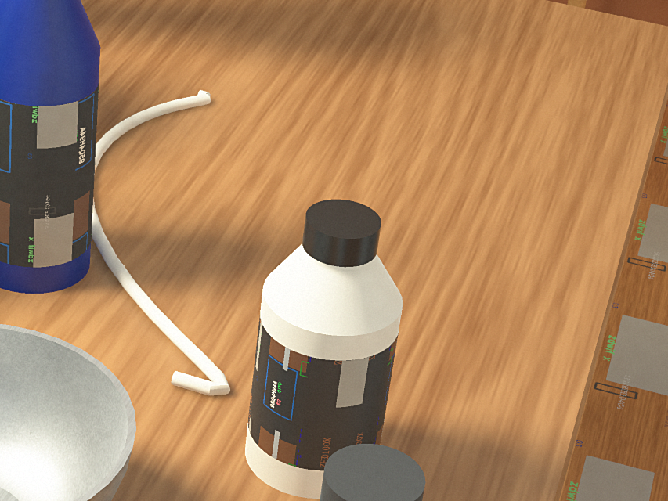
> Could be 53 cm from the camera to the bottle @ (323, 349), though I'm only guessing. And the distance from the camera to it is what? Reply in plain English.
Relative to the camera, the bottle @ (323, 349) sits at a depth of 68.7 cm.
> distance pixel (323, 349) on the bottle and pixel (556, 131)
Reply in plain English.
The straight-line distance between pixel (323, 349) on the bottle and pixel (556, 131) is 39.1 cm.
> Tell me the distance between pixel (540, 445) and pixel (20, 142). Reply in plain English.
Going straight from pixel (540, 445) to pixel (20, 142) covers 26.9 cm.
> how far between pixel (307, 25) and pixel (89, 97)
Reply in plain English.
Going straight from pixel (307, 25) to pixel (89, 97) covers 35.3 cm.
